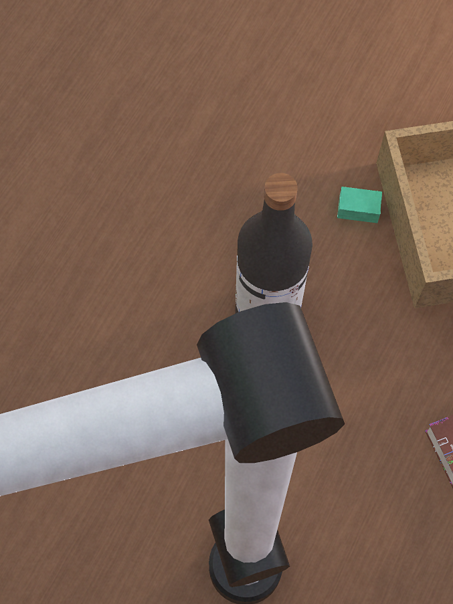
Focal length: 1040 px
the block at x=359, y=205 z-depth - 126cm
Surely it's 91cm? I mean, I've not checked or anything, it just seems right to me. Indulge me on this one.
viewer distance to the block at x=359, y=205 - 126cm
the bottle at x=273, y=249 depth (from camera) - 102cm
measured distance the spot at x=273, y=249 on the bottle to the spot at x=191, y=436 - 50cm
